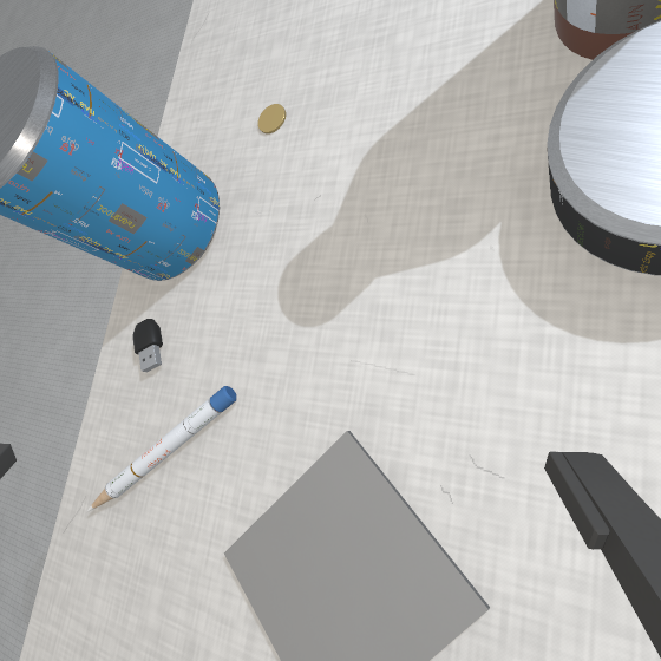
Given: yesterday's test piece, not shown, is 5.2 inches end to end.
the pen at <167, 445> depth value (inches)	9.6
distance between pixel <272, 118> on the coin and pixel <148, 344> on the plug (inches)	5.9
